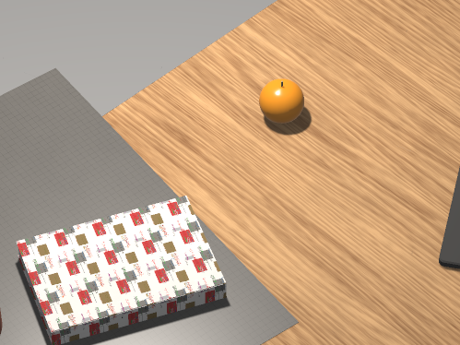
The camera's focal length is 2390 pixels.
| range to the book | 10.5 feet |
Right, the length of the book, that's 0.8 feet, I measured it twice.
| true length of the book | 0.8 feet |
